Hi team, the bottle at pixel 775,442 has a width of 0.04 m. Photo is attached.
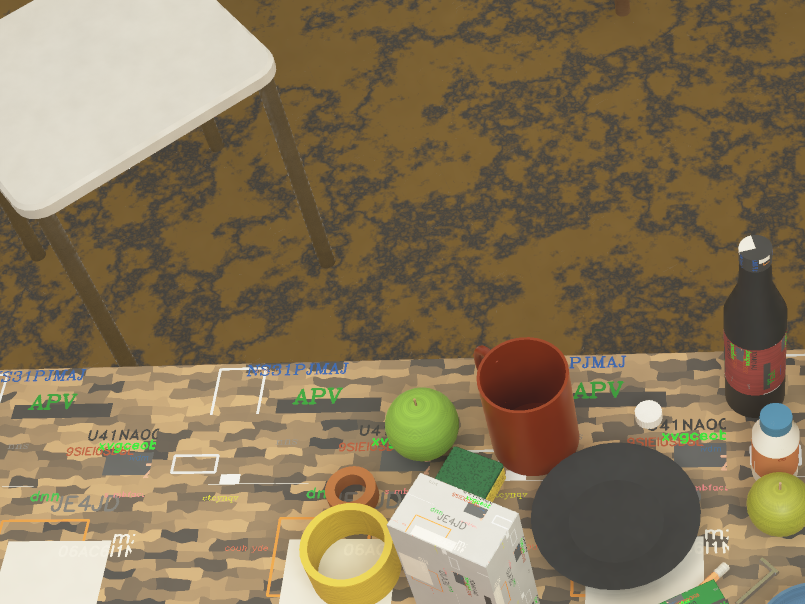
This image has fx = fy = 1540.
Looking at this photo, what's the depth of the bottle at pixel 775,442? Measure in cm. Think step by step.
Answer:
Physical span = 4.0 cm (from the question)
Edges: (752, 442), (798, 442)
Span in pixels = 798 - 752 = 46 px
Depth = focal length * physical span / span in pixels = 1540 * 4.0 / 46 = 133.9 cm
